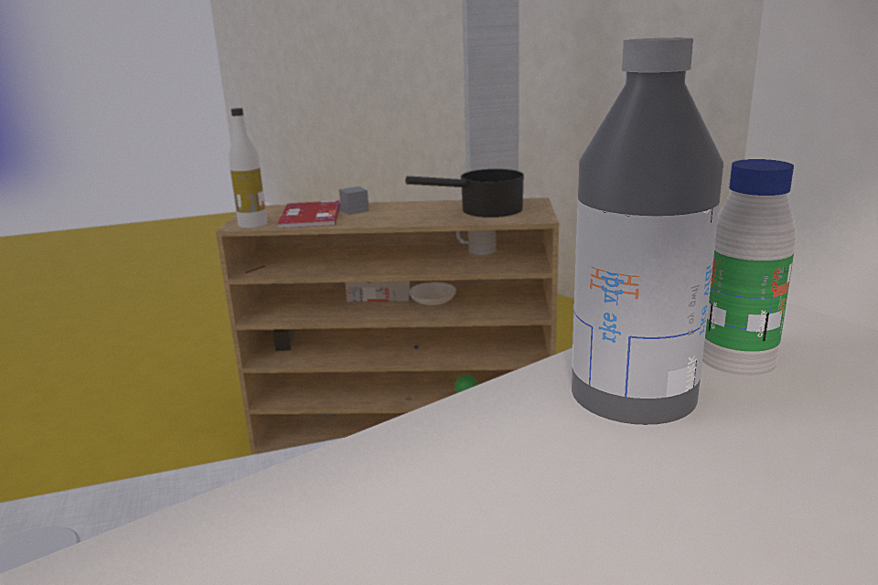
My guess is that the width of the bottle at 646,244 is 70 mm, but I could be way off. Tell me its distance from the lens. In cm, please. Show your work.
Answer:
Real span ~ 6.3 cm
Edges: (577, 227), (715, 233)
Apparent span = sqrt((715 - 577)**2 + (233 - 227)**2) = 138 px
Focal length ~ 710 px
Depth = focal length * real span / apparent span = 710 * 6.3 / 138 = 32.4 cm
